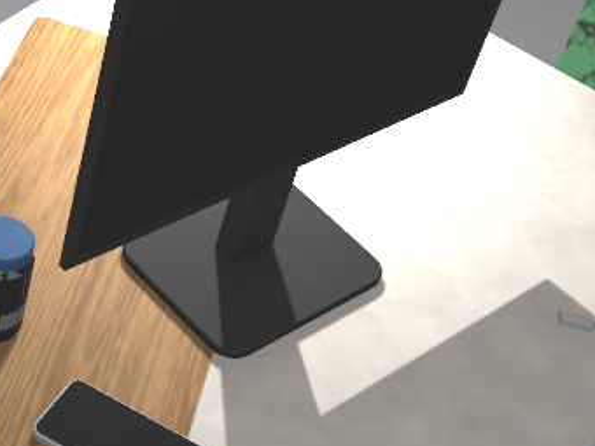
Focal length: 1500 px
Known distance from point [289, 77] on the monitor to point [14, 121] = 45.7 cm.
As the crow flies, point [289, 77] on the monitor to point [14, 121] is 45.7 cm.
